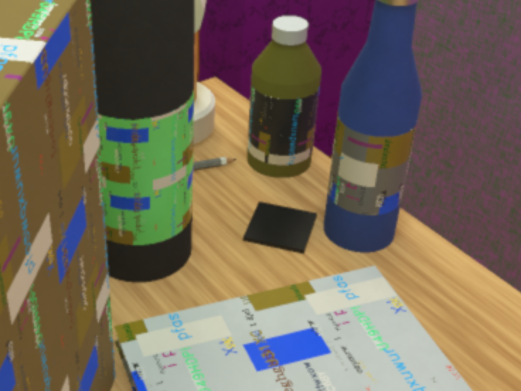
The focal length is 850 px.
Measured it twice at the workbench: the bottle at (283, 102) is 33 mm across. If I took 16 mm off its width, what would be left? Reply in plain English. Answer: That would be 17 mm.
